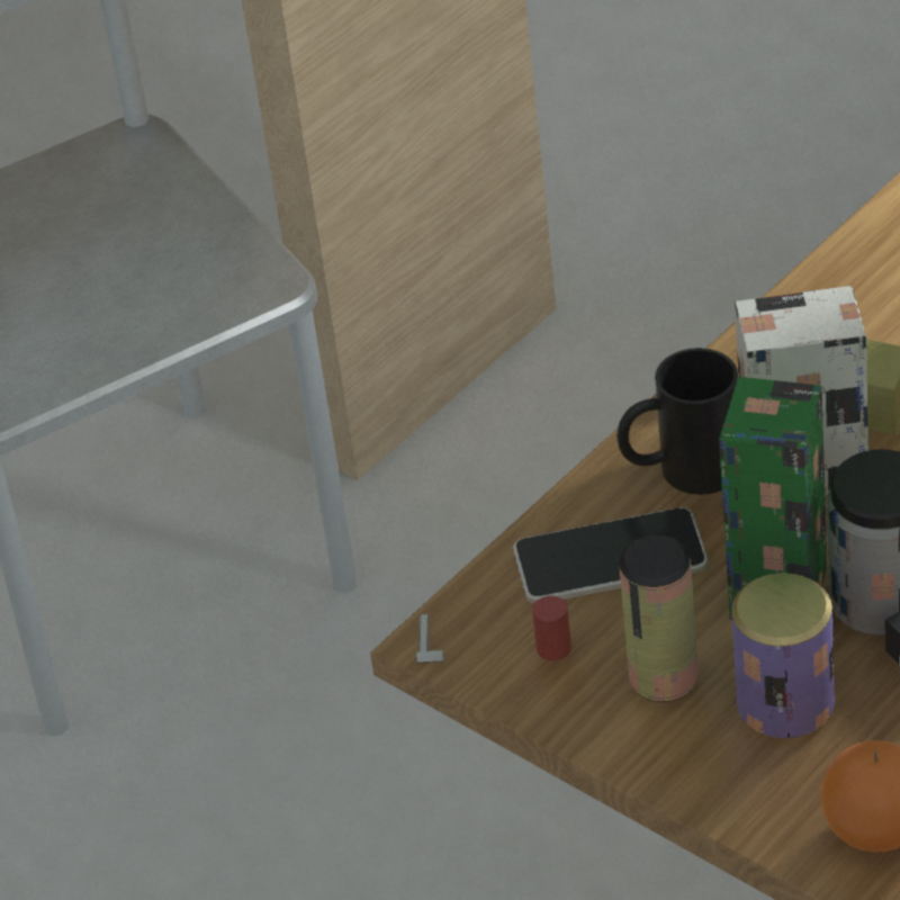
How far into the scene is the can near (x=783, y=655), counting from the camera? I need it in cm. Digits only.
251
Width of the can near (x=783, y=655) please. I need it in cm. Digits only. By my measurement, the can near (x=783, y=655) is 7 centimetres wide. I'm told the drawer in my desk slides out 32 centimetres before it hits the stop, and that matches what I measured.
7
